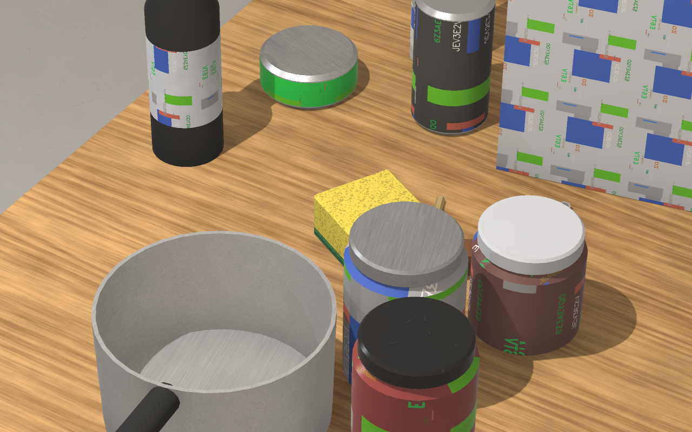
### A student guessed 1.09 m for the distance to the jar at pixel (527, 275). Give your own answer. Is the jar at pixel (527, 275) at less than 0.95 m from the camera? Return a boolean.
false

